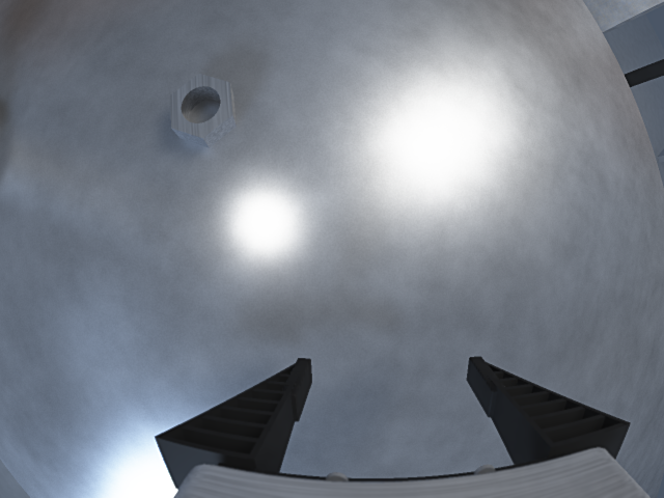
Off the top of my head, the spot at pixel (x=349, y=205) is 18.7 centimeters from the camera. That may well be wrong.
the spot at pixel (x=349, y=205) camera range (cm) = 17.2
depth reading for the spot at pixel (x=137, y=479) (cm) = 15
